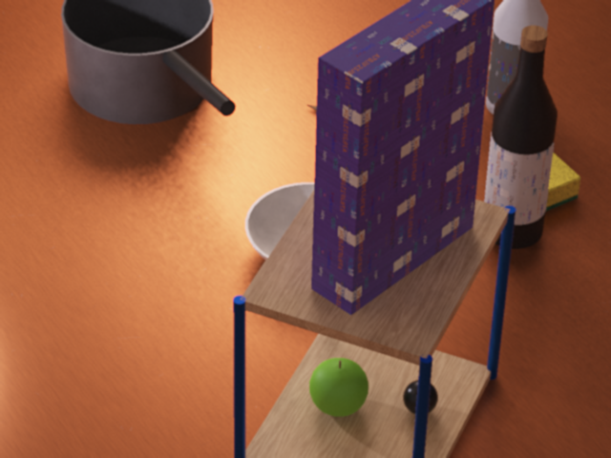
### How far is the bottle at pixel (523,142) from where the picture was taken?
248cm

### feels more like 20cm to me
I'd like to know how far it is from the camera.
248cm

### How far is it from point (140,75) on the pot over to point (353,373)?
59cm

